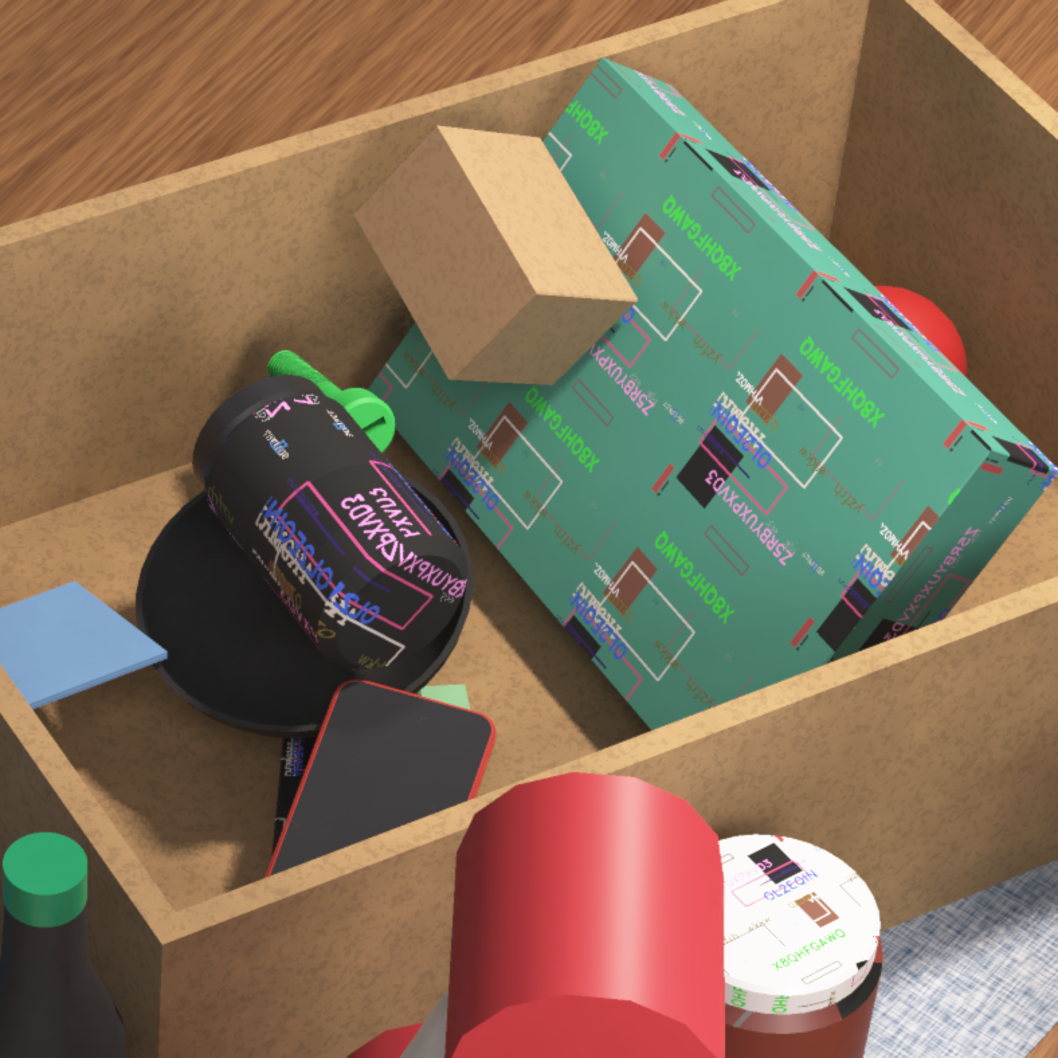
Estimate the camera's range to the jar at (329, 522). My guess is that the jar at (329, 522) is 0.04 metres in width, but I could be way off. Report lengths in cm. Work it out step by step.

Real size ≈ 7.2 cm
Edge pixels: (261, 574), (394, 468)
Apparent size = √((394 - 261)² + (574 - 468)²) = 170 px
Focal length ≈ 4250 px
Depth = focal length × real size / apparent size = 4250 × 7.2 / 170 = 180.0 cm
